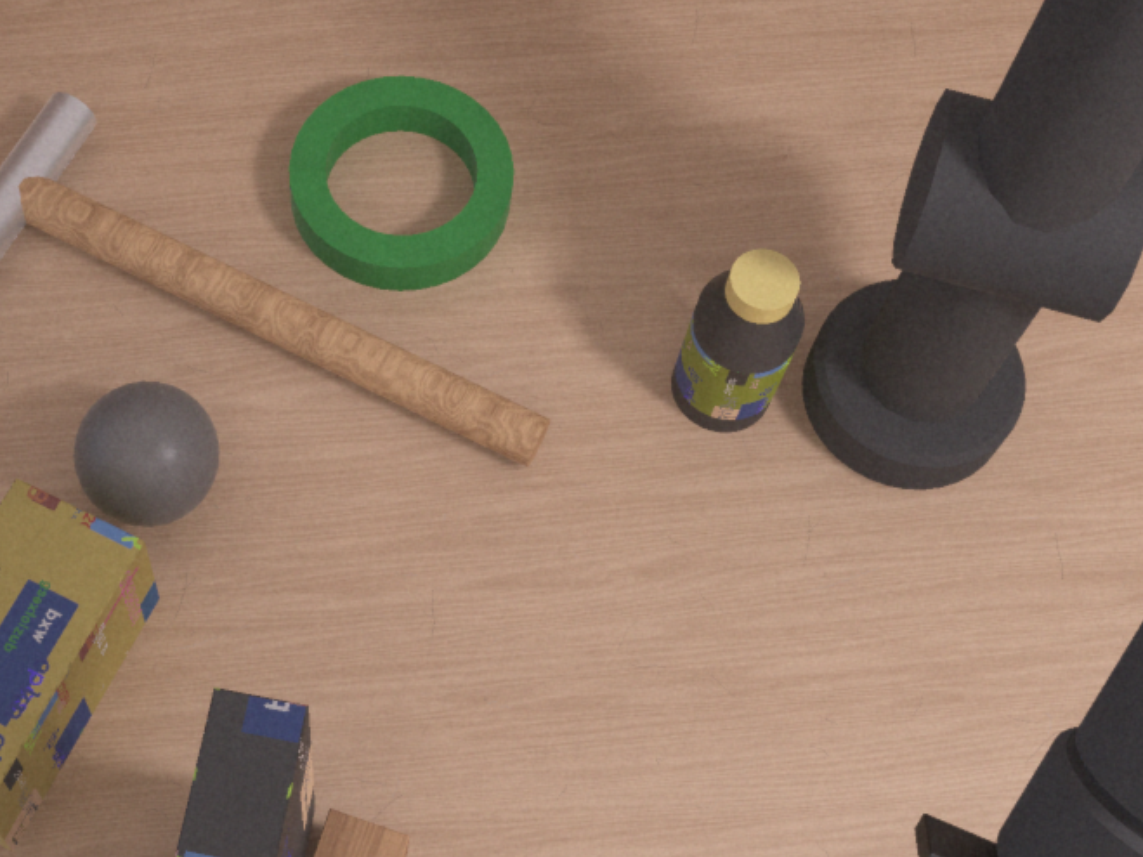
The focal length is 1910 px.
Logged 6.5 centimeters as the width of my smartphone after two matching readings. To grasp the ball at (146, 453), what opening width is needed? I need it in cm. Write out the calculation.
Distance from the camera ≈ 85.2 cm
Edges: (73, 454), (219, 454)
Size in the image = 219 - 73 = 146 px
Real size = distance from the camera × size in the image / focal length = 85.2 × 146 / 1910 = 6.5 cm
